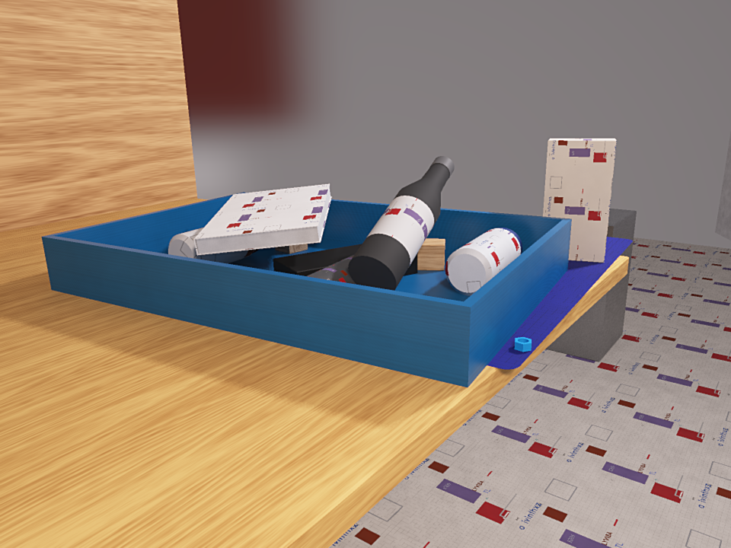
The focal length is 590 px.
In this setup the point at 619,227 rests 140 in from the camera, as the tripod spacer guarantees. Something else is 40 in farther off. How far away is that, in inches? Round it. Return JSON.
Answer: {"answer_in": 180}
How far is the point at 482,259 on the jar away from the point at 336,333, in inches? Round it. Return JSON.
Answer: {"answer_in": 13}
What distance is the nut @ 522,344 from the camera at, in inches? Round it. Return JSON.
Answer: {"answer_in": 32}
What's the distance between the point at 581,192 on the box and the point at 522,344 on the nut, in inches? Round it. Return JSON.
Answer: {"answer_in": 20}
